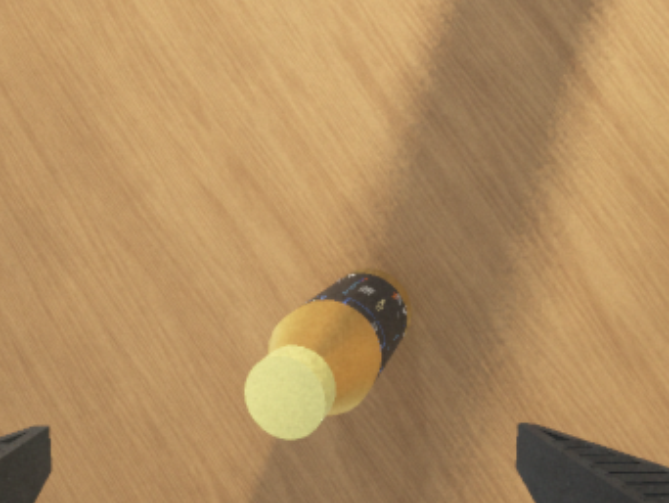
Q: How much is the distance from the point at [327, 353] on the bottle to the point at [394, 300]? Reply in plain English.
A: 8.6 centimetres or so.
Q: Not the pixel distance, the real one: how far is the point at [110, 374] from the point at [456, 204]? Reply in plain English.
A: Just about 24.7 centimetres.
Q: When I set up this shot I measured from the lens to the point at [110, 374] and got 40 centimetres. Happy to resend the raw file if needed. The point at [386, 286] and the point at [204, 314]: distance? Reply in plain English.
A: Straight line: 12.2 centimetres.
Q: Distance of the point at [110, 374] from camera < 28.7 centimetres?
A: Nope.
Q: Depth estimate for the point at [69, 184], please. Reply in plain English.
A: The camera is 38.8 centimetres from the point at [69, 184].
